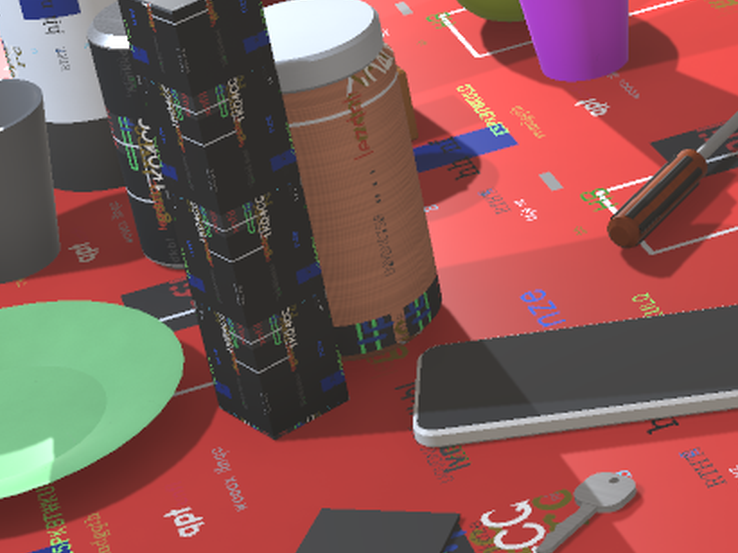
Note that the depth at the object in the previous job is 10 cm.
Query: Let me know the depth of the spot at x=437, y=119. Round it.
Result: 127 cm
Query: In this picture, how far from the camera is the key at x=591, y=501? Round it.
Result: 93 cm
